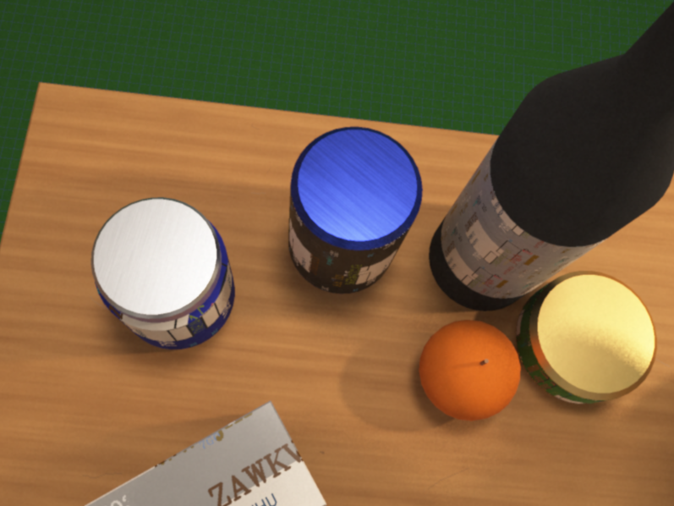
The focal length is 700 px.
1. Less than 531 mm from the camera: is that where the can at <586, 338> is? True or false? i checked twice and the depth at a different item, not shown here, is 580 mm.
true
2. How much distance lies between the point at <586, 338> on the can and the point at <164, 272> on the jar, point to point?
266 mm
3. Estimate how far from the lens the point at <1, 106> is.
1318 mm
